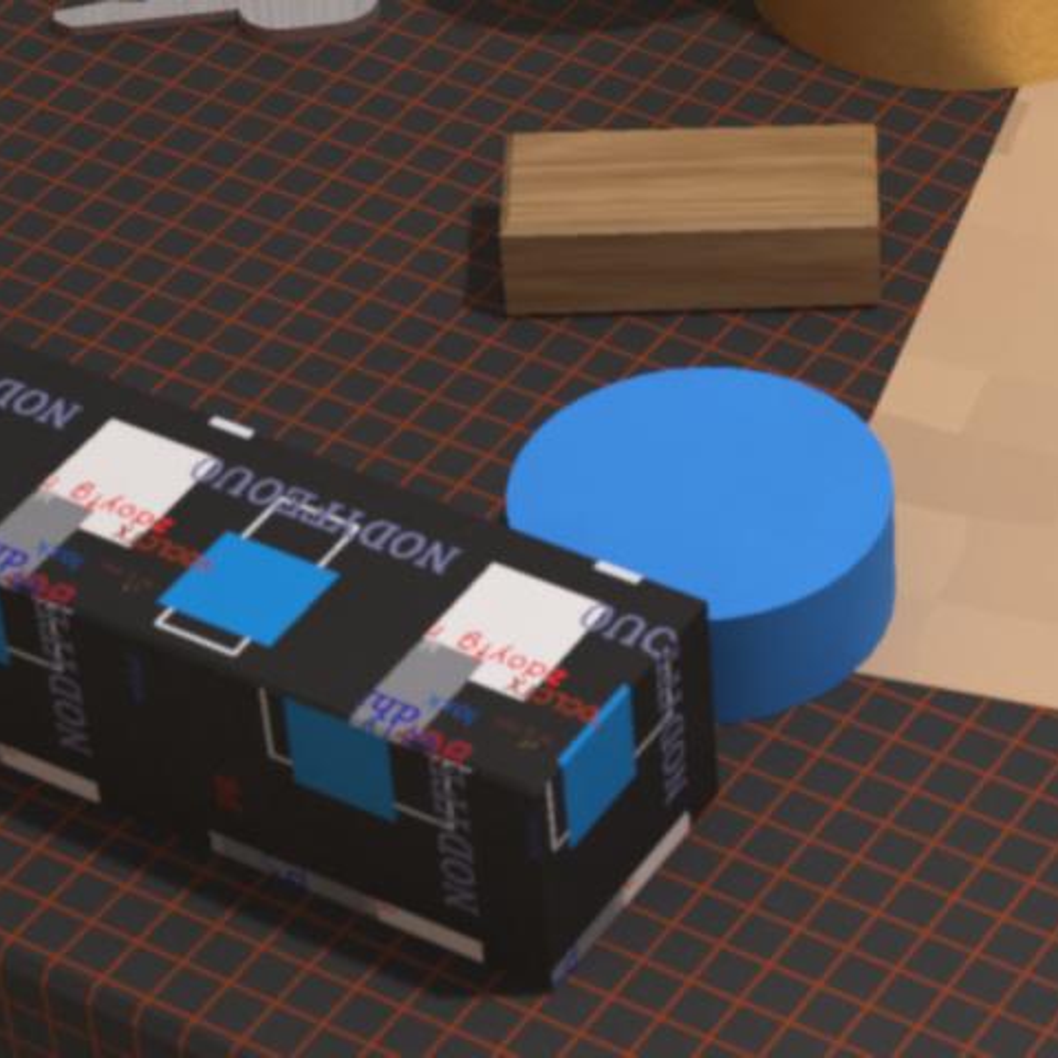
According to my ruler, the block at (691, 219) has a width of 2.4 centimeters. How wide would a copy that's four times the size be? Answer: 9.6 centimeters.
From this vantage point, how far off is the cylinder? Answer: About 56 centimeters.
